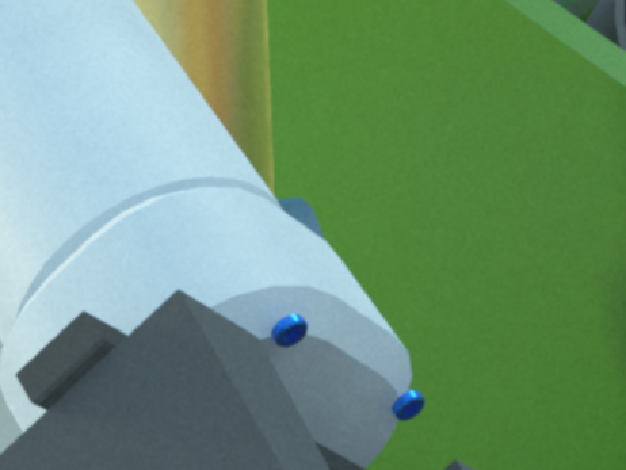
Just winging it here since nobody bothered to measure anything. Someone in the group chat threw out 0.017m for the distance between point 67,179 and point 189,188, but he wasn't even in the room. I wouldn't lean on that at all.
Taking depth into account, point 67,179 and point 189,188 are 0.018m apart.
